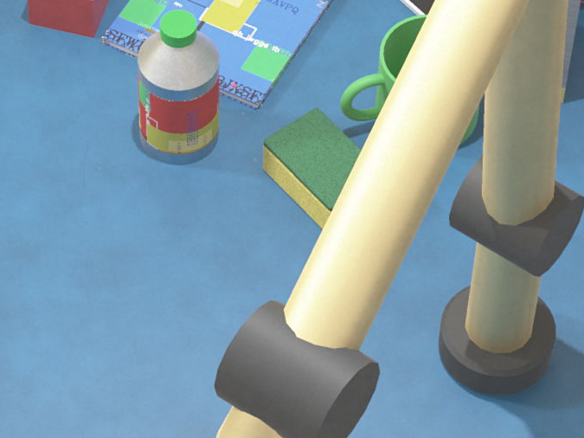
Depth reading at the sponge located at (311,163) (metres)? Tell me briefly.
About 2.28 m from the camera.
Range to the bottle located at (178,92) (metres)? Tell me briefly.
Around 2.24 m.
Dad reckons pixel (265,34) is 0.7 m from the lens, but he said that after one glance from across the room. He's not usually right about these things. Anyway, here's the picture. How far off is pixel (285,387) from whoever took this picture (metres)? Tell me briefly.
It's about 1.67 m away.
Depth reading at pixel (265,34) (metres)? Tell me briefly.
It's 2.4 m away.
